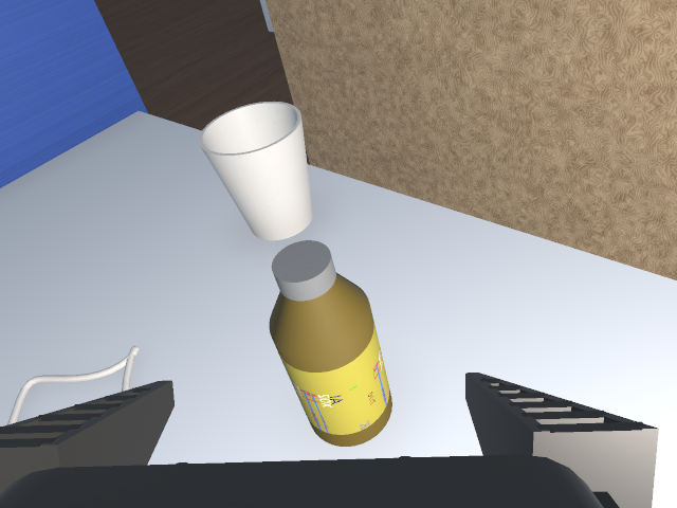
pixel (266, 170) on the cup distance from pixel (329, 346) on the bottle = 20.9 cm
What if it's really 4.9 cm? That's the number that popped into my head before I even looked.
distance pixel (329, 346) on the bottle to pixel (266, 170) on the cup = 20.9 cm
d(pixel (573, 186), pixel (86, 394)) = 64.8 cm
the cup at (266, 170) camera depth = 43.2 cm
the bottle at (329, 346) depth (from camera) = 26.5 cm
